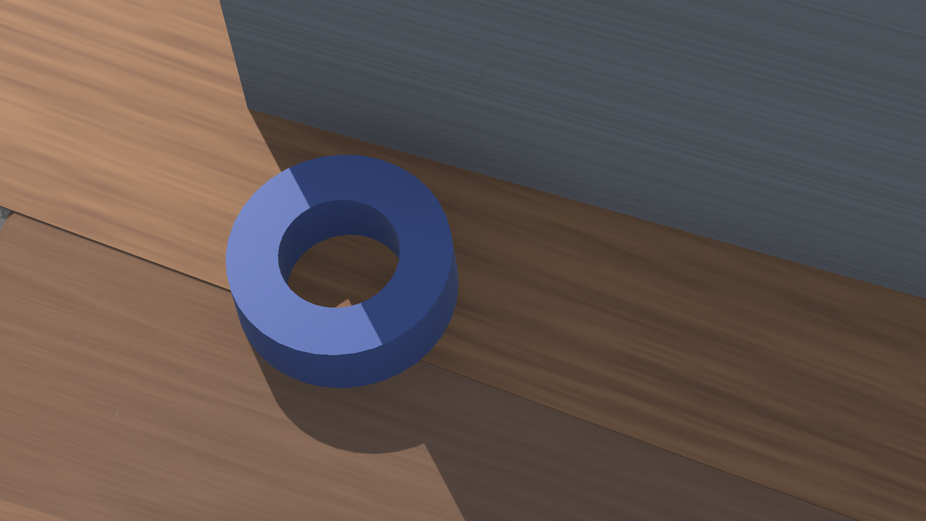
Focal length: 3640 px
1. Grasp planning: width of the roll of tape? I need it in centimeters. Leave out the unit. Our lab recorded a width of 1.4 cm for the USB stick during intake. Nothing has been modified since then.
5.9
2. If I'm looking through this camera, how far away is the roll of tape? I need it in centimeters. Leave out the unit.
96
